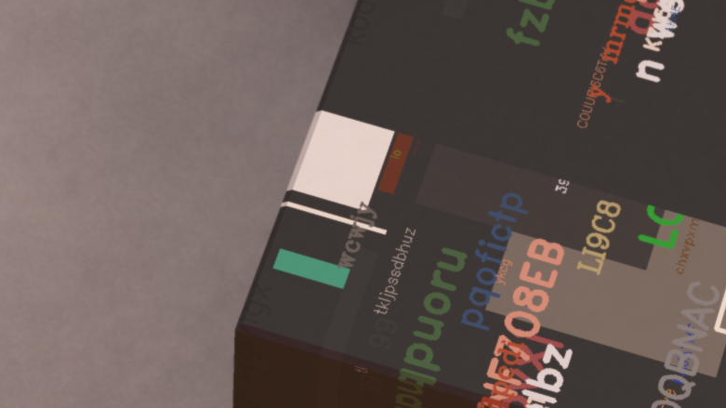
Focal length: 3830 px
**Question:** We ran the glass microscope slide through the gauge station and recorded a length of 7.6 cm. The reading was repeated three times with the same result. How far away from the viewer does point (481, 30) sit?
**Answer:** 50.5 cm

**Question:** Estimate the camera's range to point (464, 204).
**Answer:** 49.2 cm

